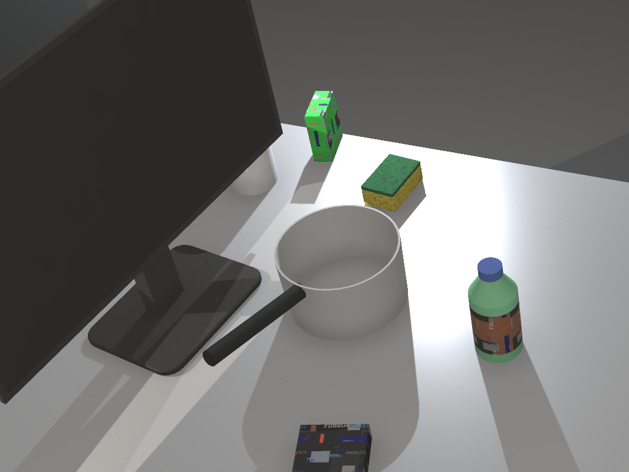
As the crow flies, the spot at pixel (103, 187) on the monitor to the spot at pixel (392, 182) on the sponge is 46cm.
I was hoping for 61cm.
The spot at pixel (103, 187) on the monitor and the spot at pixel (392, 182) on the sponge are 46cm apart.
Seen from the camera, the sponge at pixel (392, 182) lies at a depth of 171cm.
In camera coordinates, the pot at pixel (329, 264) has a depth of 165cm.
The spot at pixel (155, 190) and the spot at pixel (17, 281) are 24cm apart.
